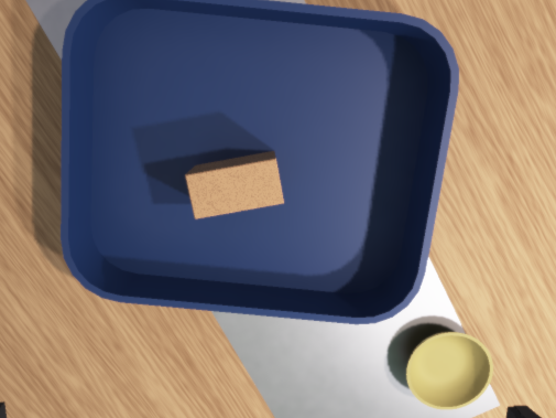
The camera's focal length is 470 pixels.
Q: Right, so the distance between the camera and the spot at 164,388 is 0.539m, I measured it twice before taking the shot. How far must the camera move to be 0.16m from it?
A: 0.379m
